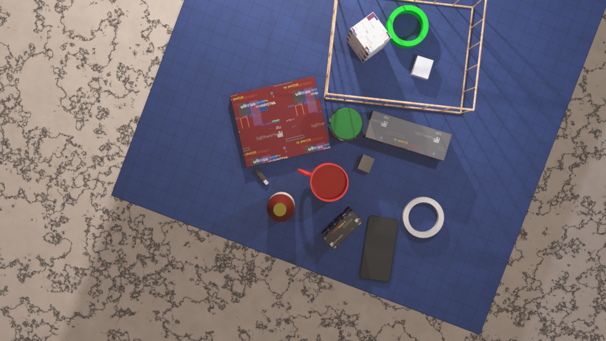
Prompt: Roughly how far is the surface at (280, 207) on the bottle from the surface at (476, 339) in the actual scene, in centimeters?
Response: 111 centimetres

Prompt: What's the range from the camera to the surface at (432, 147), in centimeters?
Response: 213 centimetres.

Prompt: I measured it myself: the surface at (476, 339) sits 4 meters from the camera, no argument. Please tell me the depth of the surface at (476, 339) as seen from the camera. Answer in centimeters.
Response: No need to estimate: it's 400 centimetres.

